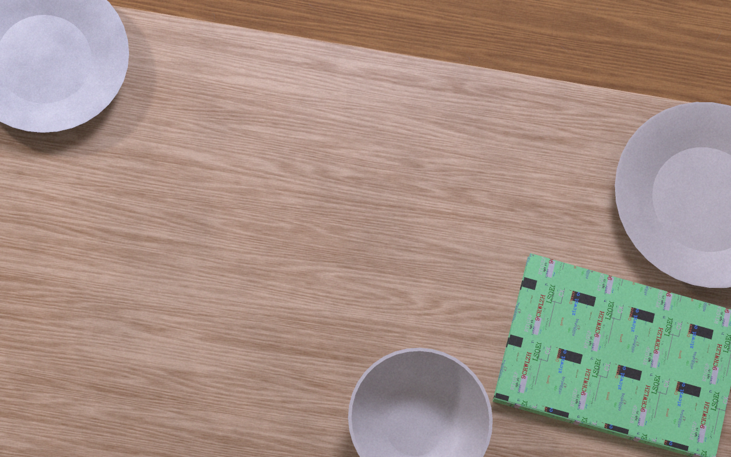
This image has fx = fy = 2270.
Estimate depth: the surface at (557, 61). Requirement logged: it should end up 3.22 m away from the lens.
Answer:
2.84 m
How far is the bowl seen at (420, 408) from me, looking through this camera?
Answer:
2.03 m
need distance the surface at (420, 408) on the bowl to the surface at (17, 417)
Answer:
0.36 m
